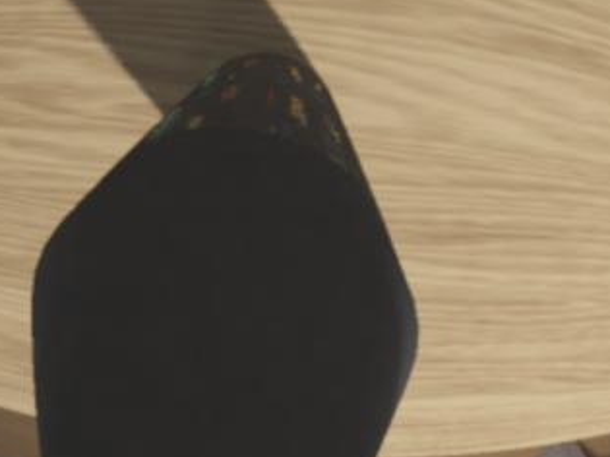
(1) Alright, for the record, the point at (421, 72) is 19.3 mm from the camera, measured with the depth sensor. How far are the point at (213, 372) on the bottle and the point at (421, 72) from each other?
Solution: 18.1 cm
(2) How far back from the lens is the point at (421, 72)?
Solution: I think there's been a mix-up: it looks like 19.3 cm, not 19.3 mm.
